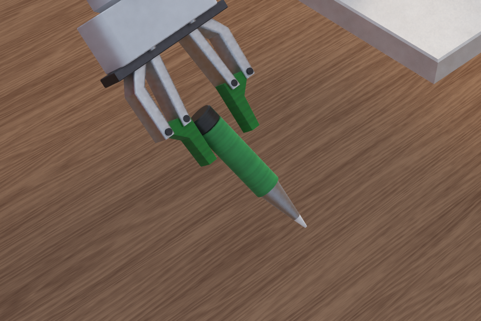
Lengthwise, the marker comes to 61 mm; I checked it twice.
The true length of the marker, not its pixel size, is 61 mm.
